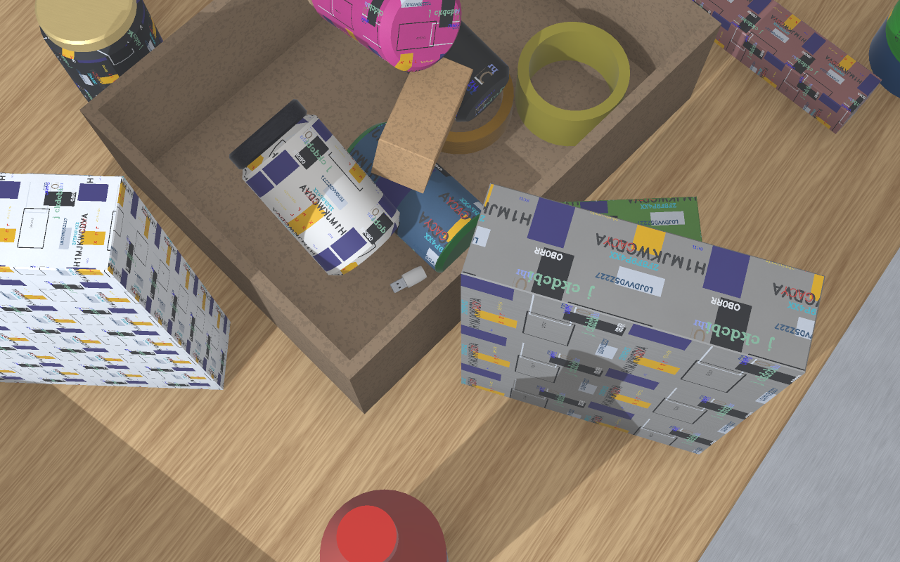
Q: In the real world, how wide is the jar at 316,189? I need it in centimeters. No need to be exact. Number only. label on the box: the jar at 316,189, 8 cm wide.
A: 8
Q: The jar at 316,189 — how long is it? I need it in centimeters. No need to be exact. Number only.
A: 14
